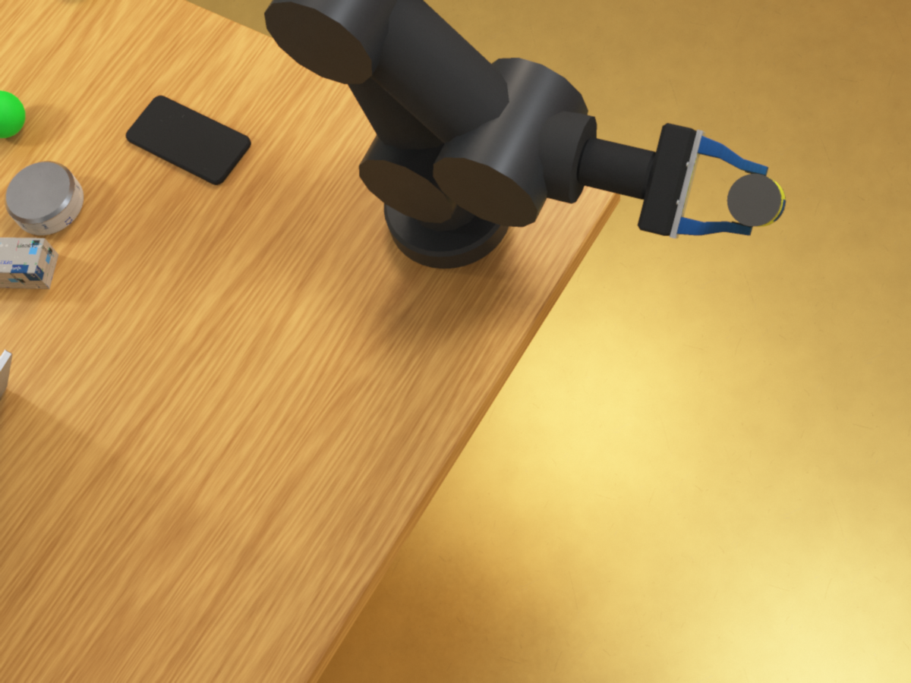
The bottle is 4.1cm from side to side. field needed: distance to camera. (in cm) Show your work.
True size ≈ 4.1 cm, as given
Opposite edges: (727, 200), (785, 200)
Apparent size = 785 - 727 = 58 px
Focal length ≈ 1330 px
Distance = focal length · true size / apparent size = 1330 · 4.1 / 58 = 94.0 cm
